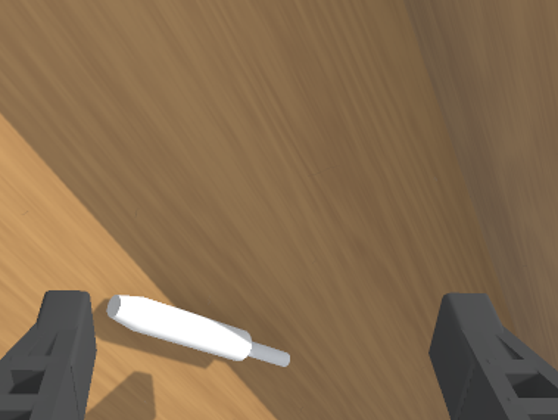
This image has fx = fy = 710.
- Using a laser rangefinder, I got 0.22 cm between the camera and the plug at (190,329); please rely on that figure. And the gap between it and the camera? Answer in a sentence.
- Roughly 17 cm. The 0.22 cm figure must have the wrong number or unit.
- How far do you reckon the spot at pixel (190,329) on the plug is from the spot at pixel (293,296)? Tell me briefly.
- Approximately 3 cm.
